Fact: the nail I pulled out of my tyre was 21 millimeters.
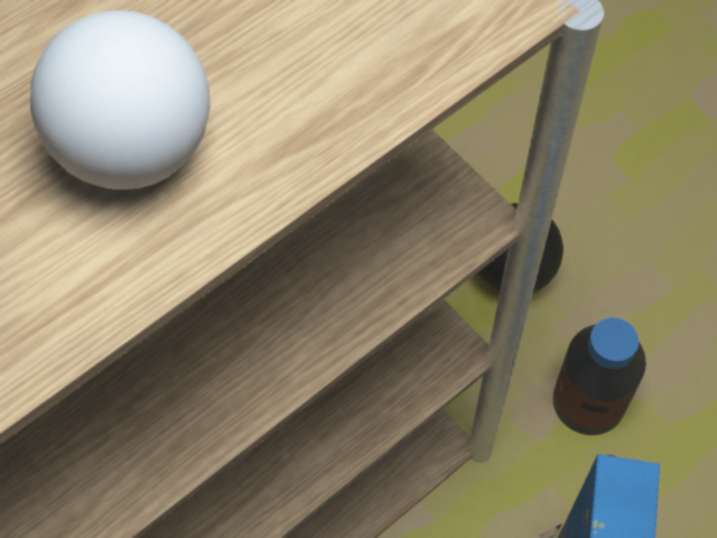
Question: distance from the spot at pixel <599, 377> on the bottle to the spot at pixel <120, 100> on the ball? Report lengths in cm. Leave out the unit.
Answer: 50.4

